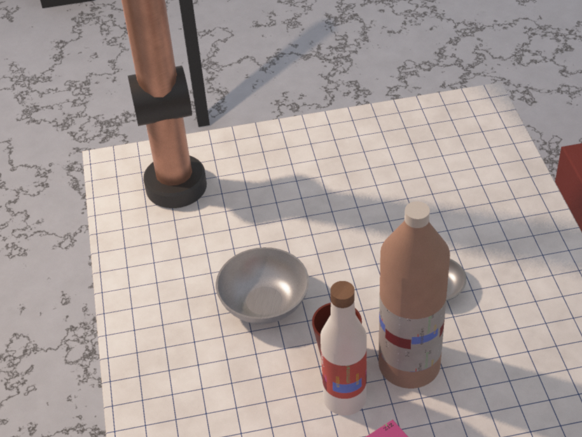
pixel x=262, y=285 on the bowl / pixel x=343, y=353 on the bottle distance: 0.3 m.
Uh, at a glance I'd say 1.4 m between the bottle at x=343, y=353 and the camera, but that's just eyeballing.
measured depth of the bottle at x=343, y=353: 1.35 m.
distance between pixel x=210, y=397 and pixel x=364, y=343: 0.26 m.
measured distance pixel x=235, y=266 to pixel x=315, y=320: 0.19 m.
